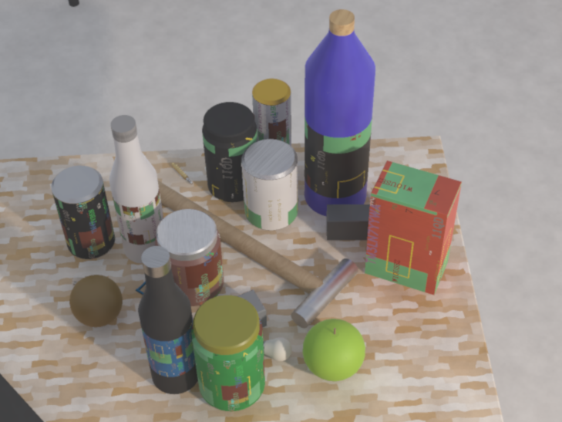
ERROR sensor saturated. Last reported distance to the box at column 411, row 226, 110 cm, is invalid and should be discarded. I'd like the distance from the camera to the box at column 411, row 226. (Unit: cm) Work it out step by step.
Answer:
True size ≈ 10.6 cm
Edge pixels: (369, 216), (451, 239)
Size in the image = √((451 - 369)² + (239 - 216)²) = 85 px
Focal length ≈ 1030 px
Depth = focal length · true size / size in the image = 1030 · 10.6 / 85 = 128.4 cm
